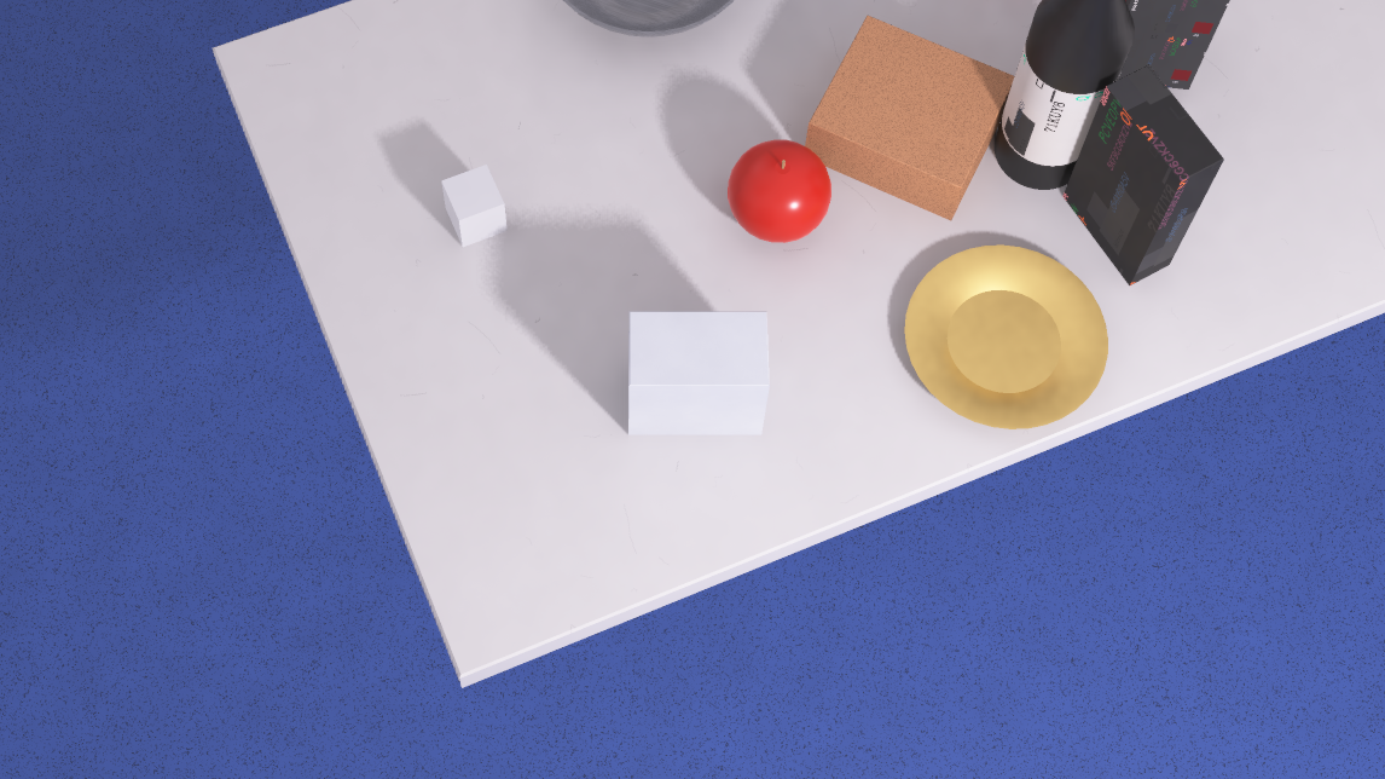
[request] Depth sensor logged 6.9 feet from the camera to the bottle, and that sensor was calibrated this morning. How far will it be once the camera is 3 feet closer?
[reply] 3.9 feet
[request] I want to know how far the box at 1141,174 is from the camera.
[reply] 7 feet
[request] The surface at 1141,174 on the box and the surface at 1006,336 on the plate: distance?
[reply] 0.8 feet
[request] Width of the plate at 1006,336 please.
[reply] 0.7 feet
